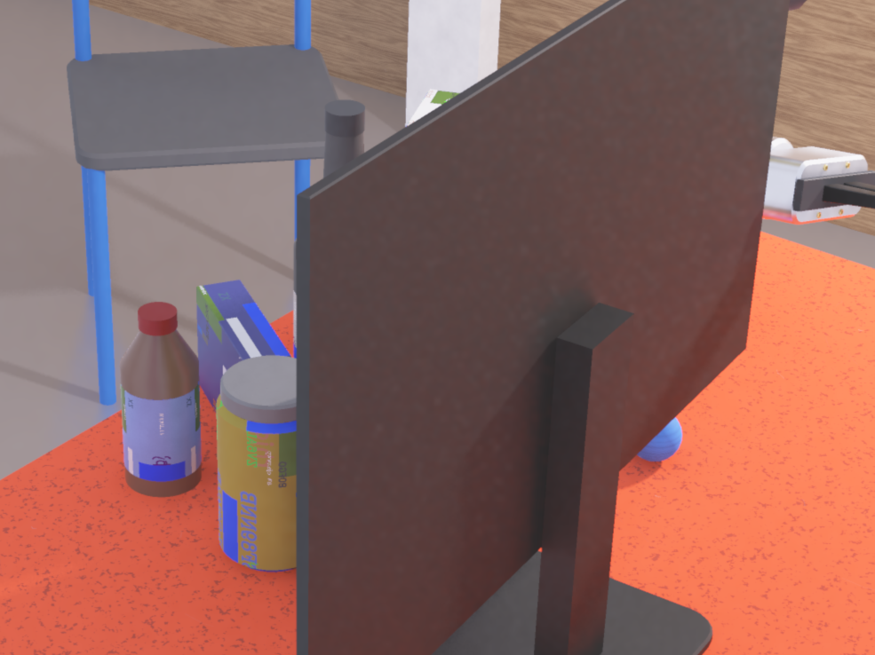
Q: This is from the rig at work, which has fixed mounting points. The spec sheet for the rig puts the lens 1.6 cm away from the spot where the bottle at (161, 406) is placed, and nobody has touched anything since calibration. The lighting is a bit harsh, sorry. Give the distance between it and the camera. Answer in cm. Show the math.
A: 1.6 cm can't be right, so I'll go by the picture.
Actual size ~ 15.7 cm
Endpoints: (157, 302), (162, 496)
Apparent size = sqrt((162 - 157)**2 + (496 - 302)**2) = 194 px
Focal length ~ 2090 px
Depth = focal length * actual size / apparent size = 2090 * 15.7 / 194 = 169.1 cm
